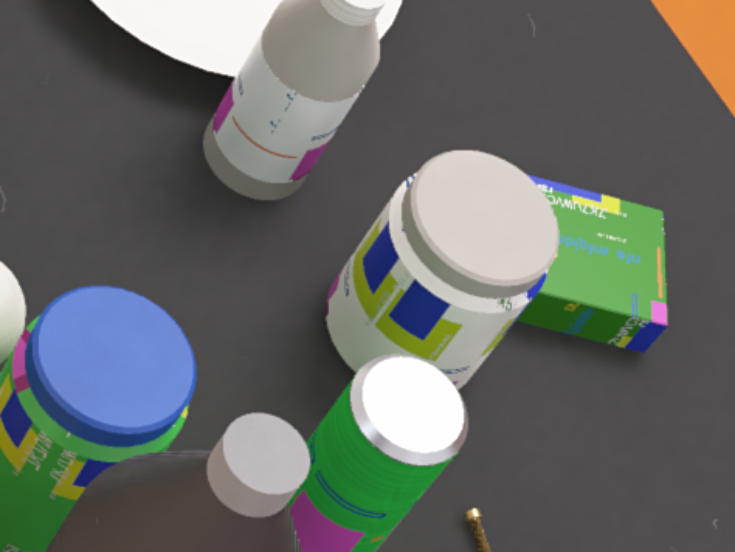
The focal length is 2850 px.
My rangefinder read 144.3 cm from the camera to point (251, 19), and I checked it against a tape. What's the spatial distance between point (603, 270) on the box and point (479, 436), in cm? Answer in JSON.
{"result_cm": 11.3}
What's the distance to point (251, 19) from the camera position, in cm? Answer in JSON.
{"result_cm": 144.3}
